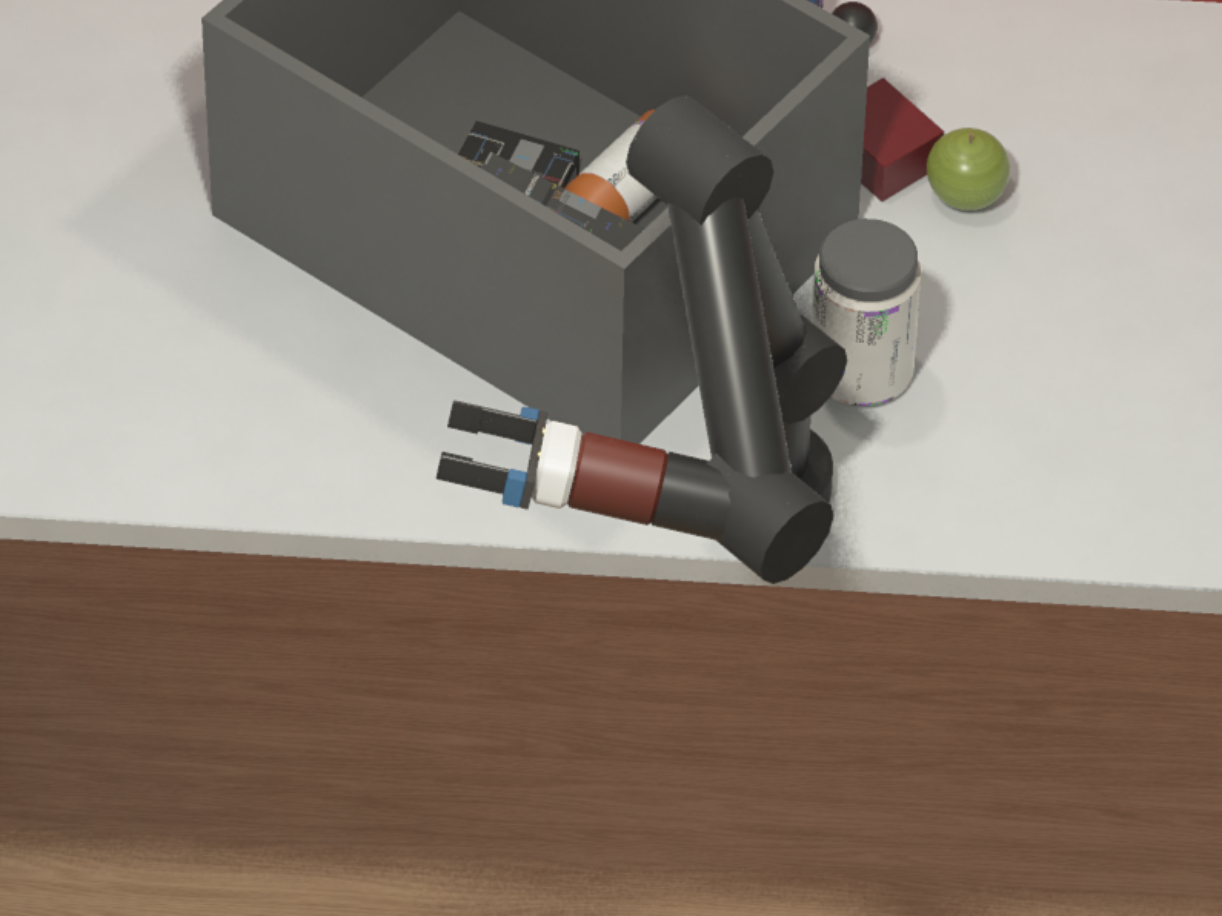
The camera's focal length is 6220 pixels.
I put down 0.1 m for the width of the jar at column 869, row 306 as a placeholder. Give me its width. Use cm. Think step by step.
Depth: about 465.2 cm
Endpoints: (812, 308), (916, 315)
Size in the image = sqrt((916 - 812)^2 + (315 - 308)^2) = 104 px
Real size = depth * size in the image / focal length = 465.2 * 104 / 6220 = 7.8 cm
